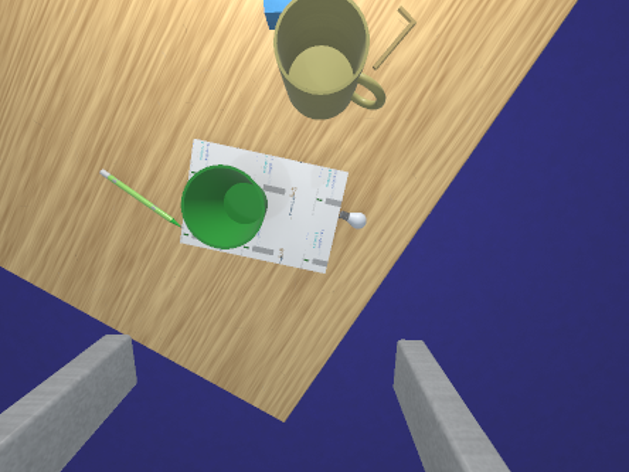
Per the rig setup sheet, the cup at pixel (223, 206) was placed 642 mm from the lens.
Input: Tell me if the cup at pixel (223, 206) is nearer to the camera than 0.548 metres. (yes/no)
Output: No
